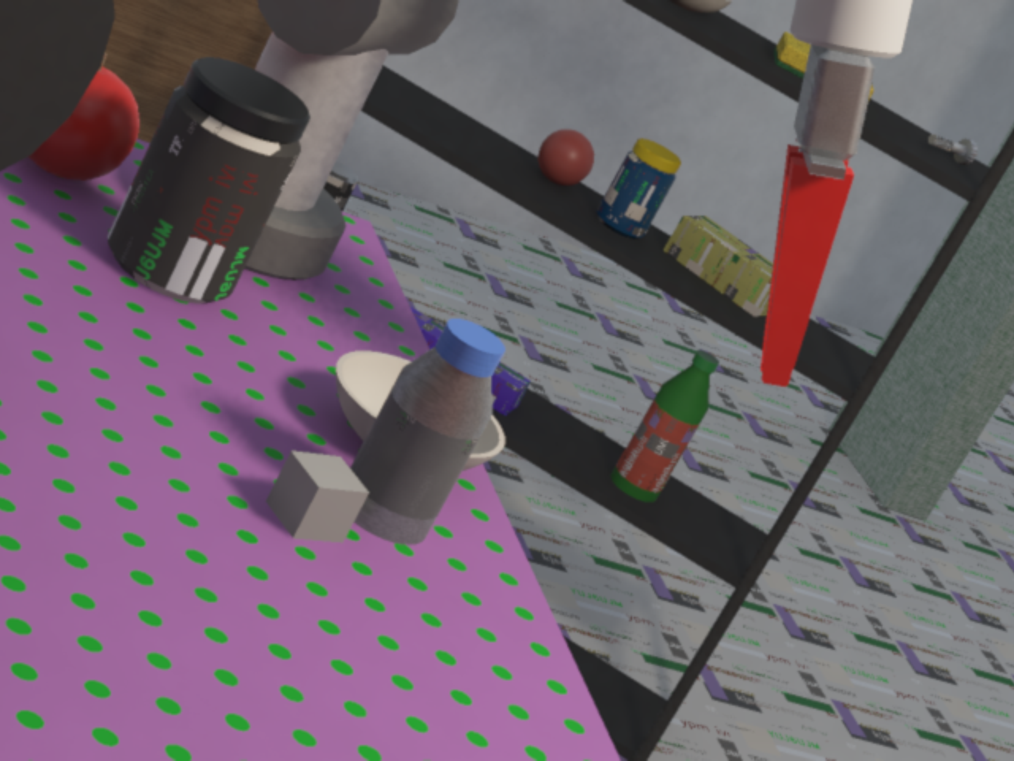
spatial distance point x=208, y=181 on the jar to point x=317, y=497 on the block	222 mm
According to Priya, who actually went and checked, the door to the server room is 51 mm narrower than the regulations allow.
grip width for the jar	71 mm
